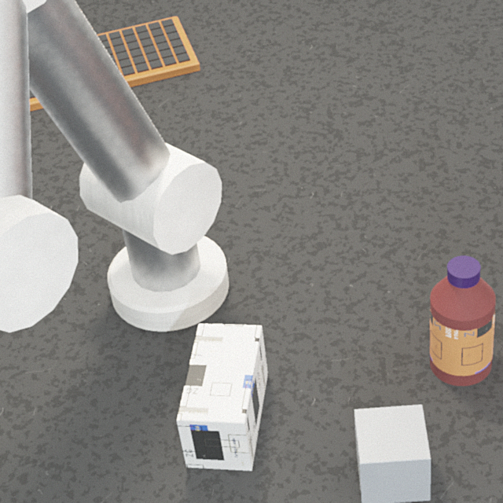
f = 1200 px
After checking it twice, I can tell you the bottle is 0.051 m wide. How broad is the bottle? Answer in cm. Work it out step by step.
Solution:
Actual size = 5.1 cm (from the question)
So the width is 5.1 cm.
